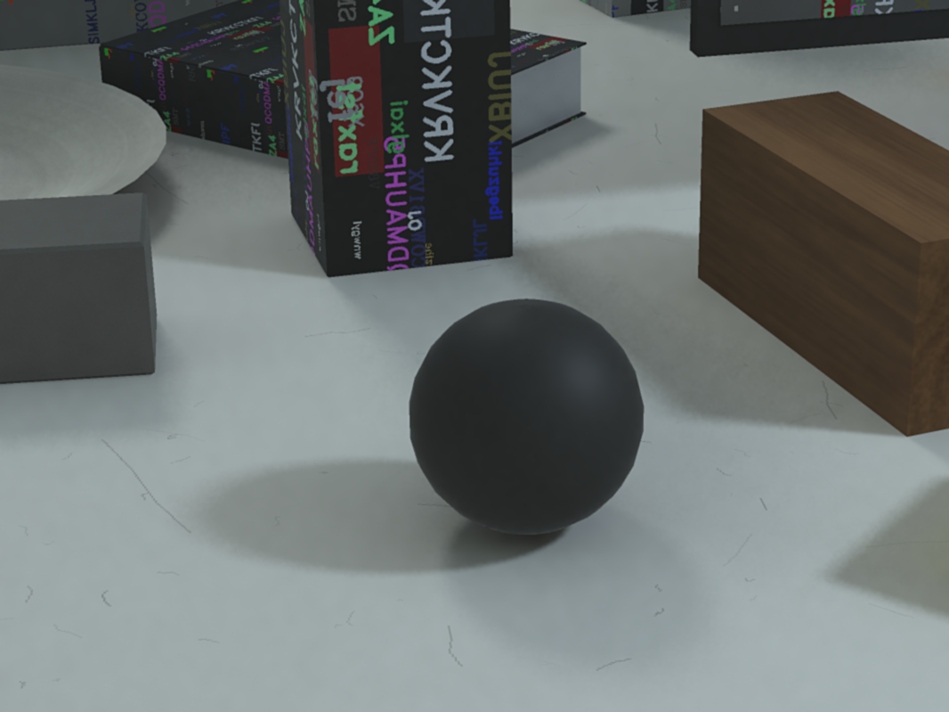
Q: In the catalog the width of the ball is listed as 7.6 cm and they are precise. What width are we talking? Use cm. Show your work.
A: Actual span = 7.6 cm (your figure)
There's nothing to calculate: the width is 7.6 cm.
